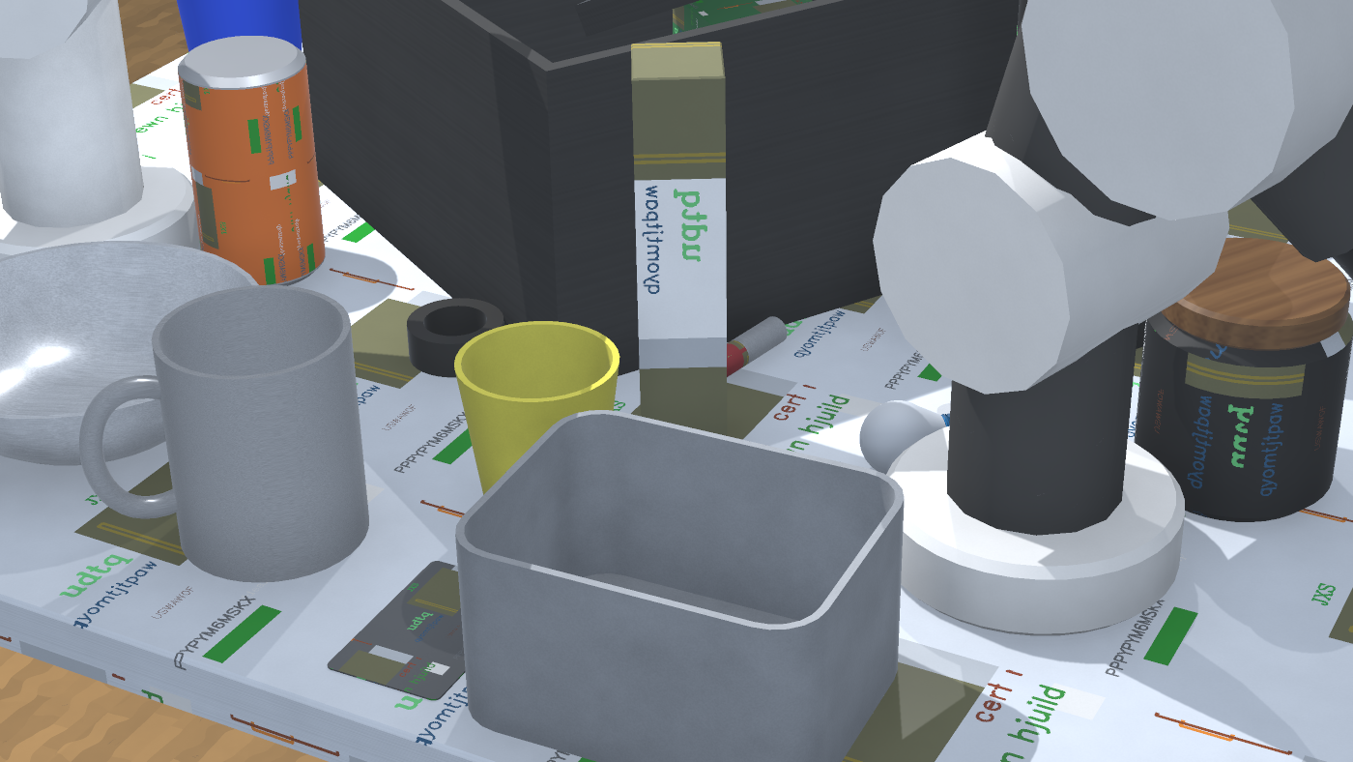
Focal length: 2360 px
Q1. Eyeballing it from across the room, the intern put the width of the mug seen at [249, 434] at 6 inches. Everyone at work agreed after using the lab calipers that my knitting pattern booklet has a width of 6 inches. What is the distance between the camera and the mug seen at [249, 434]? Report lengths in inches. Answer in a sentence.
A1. That's 38.8 inches.

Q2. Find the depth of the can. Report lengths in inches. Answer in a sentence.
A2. I'd say 48 inches.

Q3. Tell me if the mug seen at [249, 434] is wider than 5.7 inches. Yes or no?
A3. No.

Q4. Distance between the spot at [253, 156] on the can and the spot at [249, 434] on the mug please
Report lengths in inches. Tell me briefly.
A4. About 10.8 inches, straight-line.

